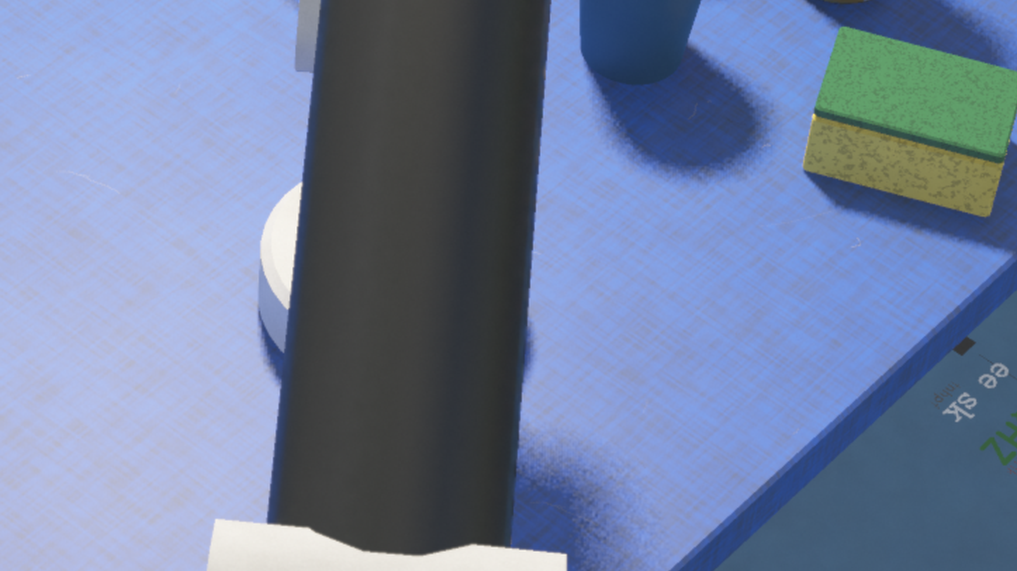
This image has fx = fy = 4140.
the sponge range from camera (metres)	1.79
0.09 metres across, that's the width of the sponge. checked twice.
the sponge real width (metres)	0.09
